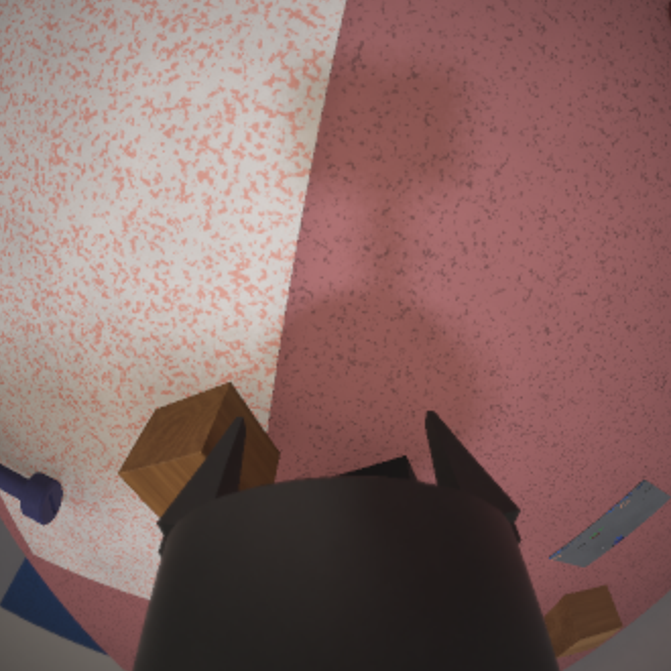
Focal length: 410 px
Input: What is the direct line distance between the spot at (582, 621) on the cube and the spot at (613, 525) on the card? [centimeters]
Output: approximately 10.9 centimetres
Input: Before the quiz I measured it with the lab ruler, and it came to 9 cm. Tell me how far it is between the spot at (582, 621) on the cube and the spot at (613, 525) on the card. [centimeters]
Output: 9 centimetres
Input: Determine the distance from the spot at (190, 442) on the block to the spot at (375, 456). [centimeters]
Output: approximately 7.1 centimetres
